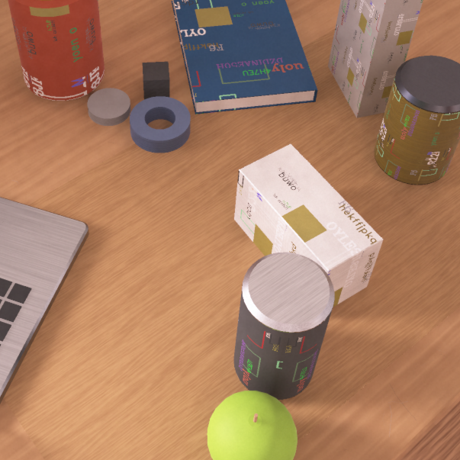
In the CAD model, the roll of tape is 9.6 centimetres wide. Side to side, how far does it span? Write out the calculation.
Actual span: about 9.6 cm (as stated)
There's nothing to calculate: the width is 9.6 cm.
